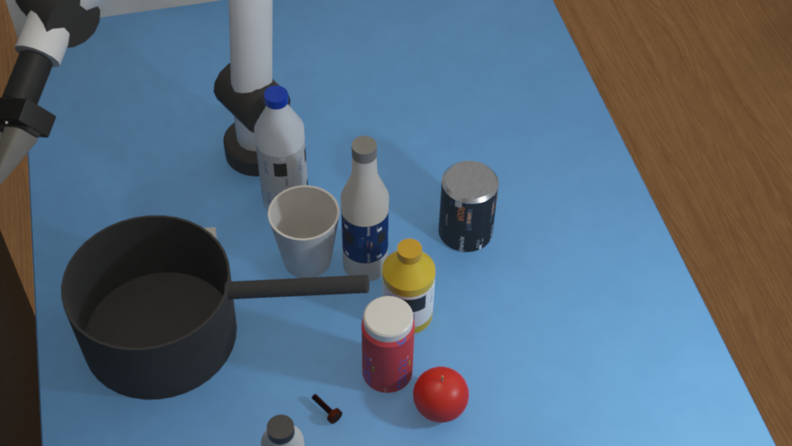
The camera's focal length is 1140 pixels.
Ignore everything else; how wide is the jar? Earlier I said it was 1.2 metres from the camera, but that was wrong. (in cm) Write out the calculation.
Depth ≈ 132.7 cm
Opposite edges: (362, 344), (413, 344)
Span in pixels = 413 - 362 = 51 px
Real span = depth × span in pixels / focal length = 132.7 × 51 / 1140 = 5.9 cm
